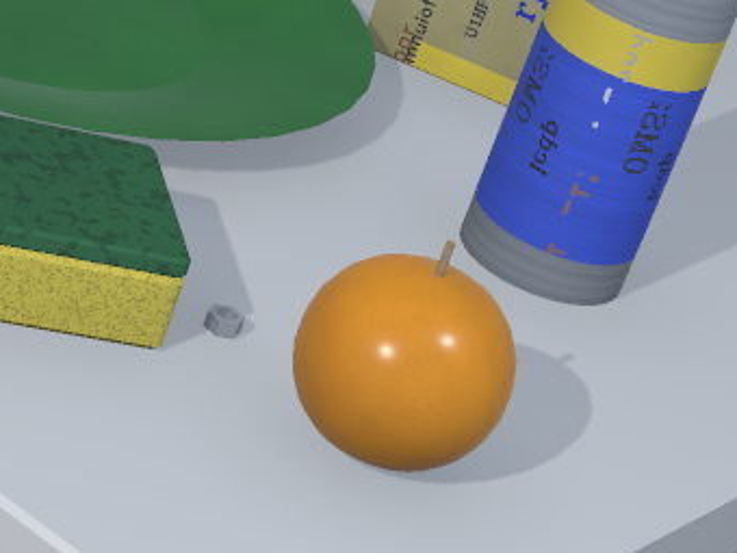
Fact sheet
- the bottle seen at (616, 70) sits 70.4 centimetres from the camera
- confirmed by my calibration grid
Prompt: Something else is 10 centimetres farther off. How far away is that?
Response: That would be 80.4 centimetres.

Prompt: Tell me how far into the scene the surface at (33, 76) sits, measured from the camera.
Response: The depth is 73.6 centimetres.

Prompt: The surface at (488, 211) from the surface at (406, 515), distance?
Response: I get 13.1 centimetres.

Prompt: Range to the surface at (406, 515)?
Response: The camera is 61.9 centimetres from the surface at (406, 515).

